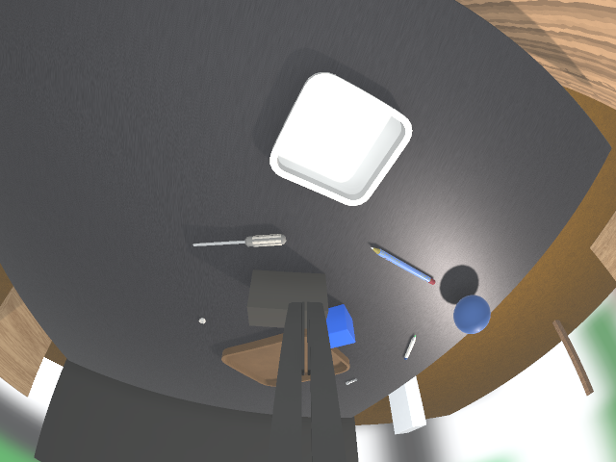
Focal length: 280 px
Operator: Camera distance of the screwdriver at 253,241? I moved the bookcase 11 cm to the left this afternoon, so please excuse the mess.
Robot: 31.5 cm
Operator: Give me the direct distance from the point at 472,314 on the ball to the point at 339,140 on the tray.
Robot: 33.7 cm
